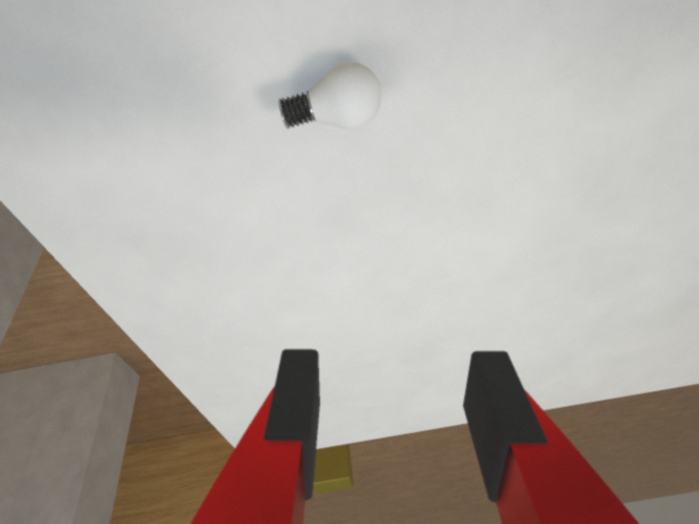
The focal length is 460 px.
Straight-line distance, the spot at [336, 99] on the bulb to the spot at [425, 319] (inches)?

~7.4 in.

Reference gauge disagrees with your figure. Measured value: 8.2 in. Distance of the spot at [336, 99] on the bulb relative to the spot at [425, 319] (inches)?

8.2 in.

